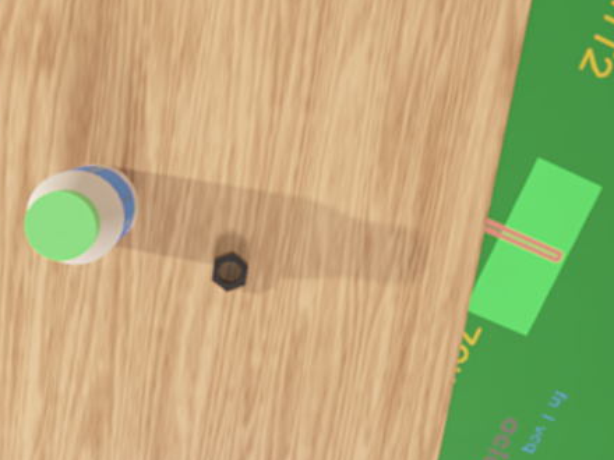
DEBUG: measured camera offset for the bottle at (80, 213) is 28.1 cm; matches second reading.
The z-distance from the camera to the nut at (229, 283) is 36.7 cm.
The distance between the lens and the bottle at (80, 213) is 28.1 cm.
